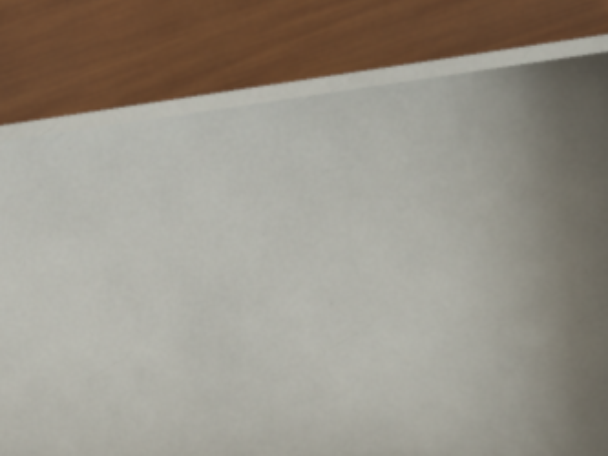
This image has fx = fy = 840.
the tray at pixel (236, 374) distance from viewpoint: 182 mm
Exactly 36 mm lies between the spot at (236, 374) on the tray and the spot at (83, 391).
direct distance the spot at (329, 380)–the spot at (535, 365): 45 mm
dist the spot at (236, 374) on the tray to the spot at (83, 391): 36 mm
